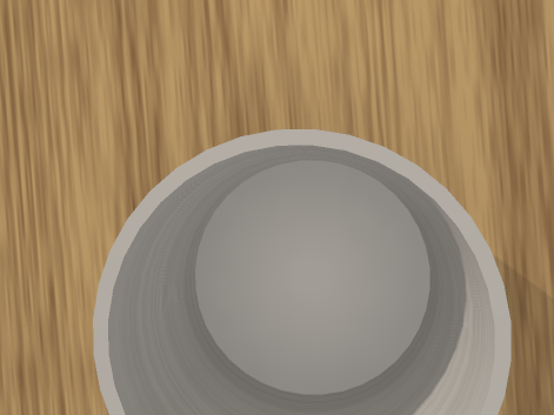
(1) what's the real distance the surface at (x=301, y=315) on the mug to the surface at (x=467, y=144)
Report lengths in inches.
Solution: 2.9 inches
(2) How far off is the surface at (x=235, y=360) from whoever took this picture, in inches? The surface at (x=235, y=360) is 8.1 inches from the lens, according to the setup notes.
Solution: 8.1 inches
